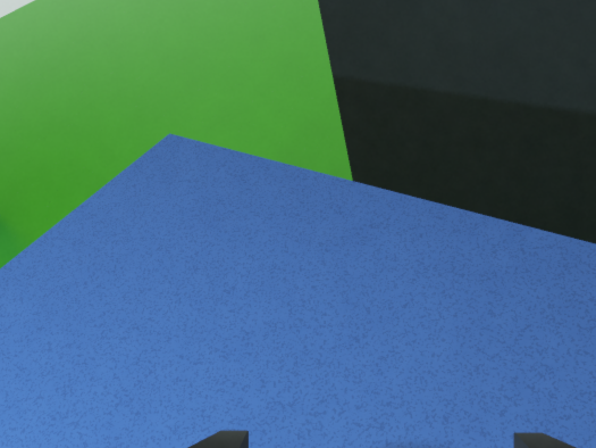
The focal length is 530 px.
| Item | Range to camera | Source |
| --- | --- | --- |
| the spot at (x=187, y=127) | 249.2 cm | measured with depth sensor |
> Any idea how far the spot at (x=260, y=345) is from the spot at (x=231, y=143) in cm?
202.5 cm
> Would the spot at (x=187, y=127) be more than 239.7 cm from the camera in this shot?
Yes
